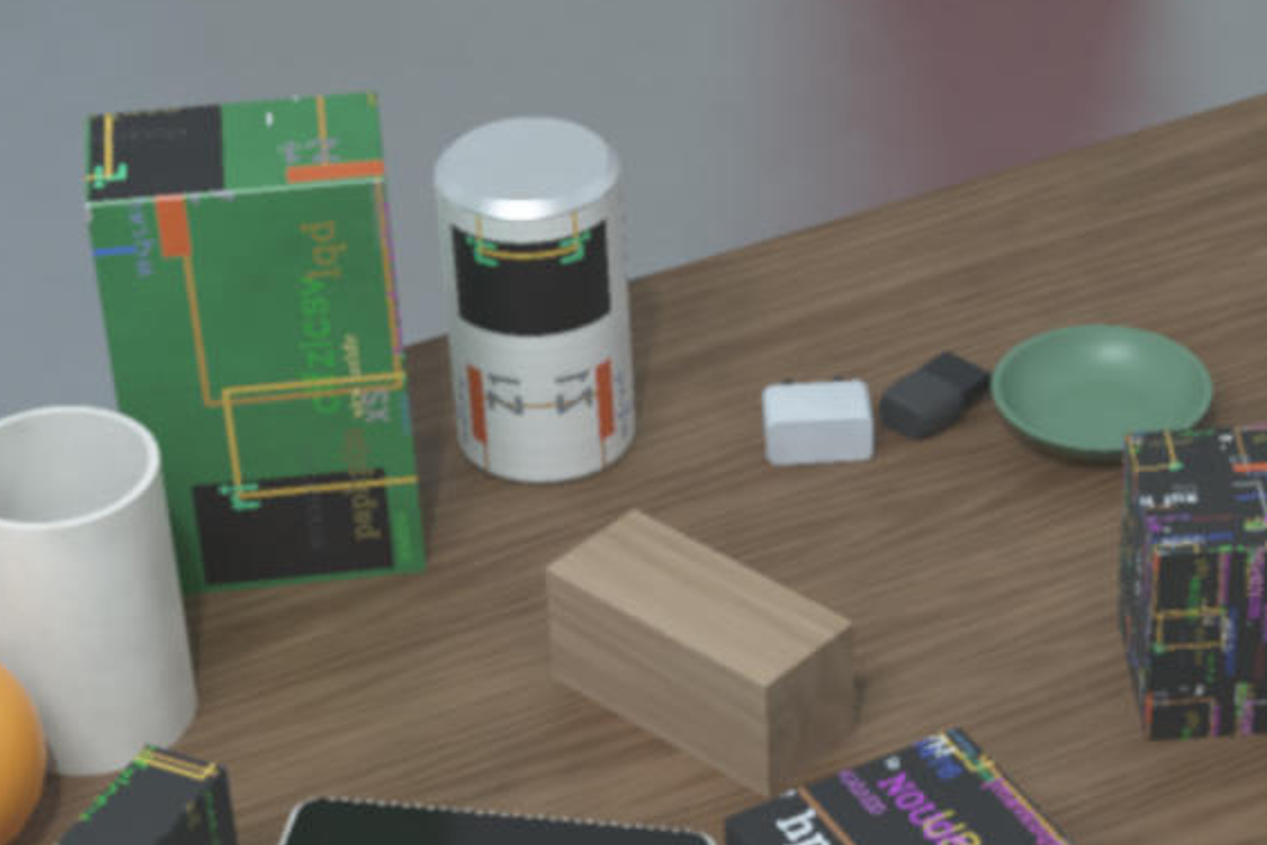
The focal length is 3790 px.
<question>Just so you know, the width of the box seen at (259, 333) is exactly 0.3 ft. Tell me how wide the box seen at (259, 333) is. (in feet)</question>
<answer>0.3 ft</answer>
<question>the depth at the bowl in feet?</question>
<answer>4.4 ft</answer>
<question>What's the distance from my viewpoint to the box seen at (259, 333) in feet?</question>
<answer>3.9 ft</answer>
